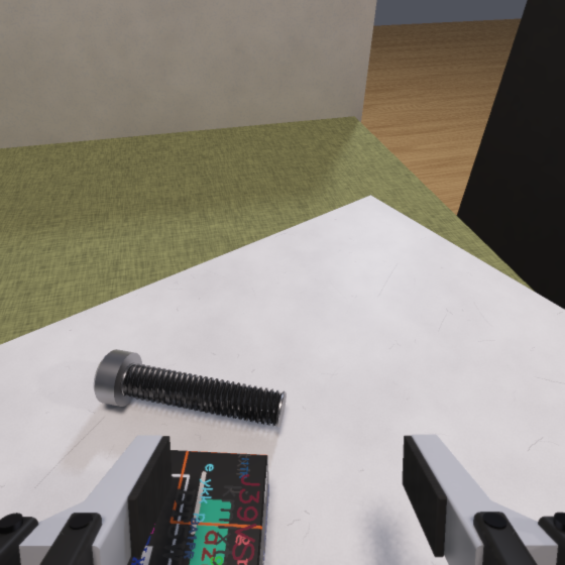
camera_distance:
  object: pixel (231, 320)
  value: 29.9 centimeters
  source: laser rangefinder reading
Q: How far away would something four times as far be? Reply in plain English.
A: That would be 119.6 centimeters.
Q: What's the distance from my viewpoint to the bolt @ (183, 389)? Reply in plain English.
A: Depth: 22.9 centimeters.
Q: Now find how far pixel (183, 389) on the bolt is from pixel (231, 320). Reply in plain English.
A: 7.9 centimeters
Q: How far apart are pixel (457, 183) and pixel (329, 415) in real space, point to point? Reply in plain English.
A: I get 180.5 centimeters.
